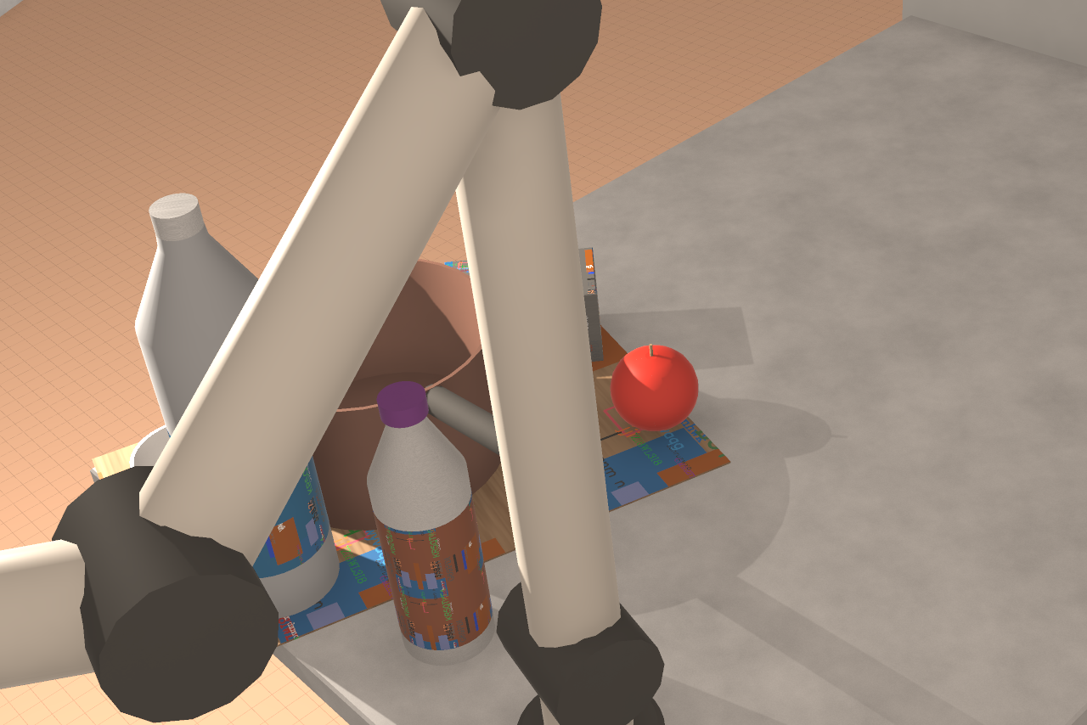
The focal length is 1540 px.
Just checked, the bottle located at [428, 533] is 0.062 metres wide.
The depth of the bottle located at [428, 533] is 0.959 metres.
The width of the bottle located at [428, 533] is 0.062 metres.
